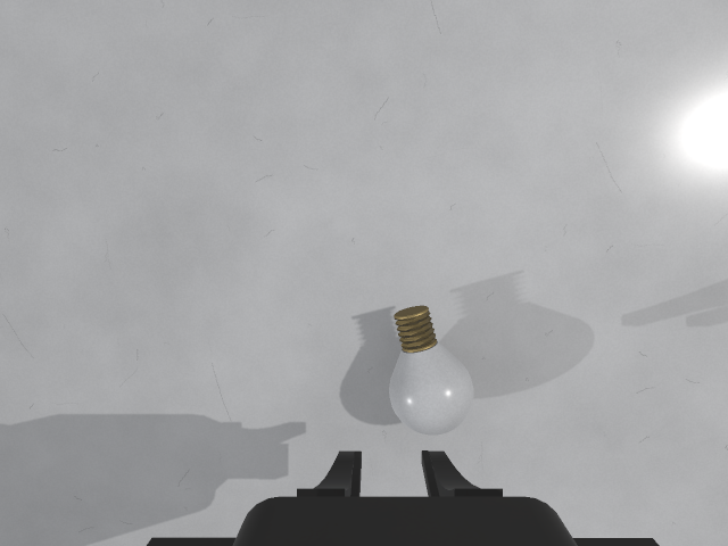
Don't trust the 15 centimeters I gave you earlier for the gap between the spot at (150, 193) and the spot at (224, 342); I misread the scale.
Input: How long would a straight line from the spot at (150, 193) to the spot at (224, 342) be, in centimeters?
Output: Approximately 6.7 cm
